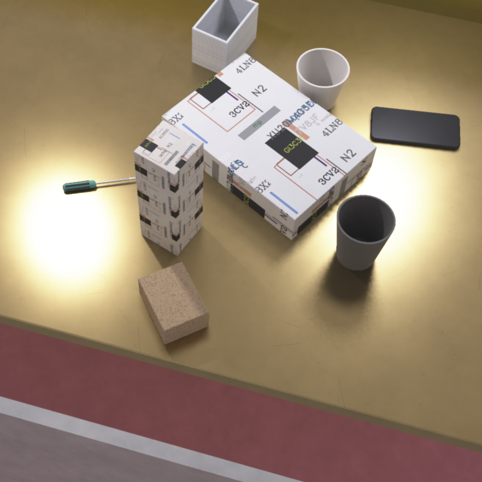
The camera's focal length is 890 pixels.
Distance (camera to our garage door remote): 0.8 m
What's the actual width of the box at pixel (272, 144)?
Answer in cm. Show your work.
Distance: about 146.4 cm
Edges: (228, 189), (304, 94)
Size in the image = sqrt((304 - 228)^2 + (189 - 94)^2) = 122 px
True size = distance * size in the image / focal length = 146.4 * 122 / 890 = 20.1 cm
